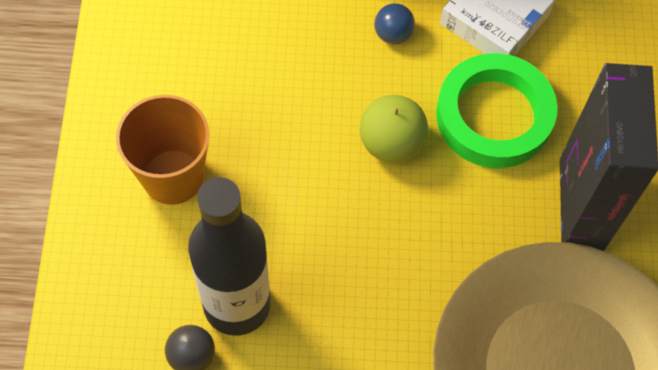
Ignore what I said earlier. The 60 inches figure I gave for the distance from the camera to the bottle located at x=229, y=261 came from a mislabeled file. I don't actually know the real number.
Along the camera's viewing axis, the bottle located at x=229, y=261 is 33 inches out.
